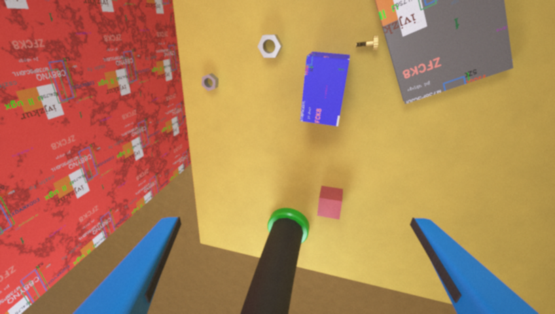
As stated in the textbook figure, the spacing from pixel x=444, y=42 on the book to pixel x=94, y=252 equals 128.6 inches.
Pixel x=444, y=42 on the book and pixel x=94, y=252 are 128.6 inches apart.
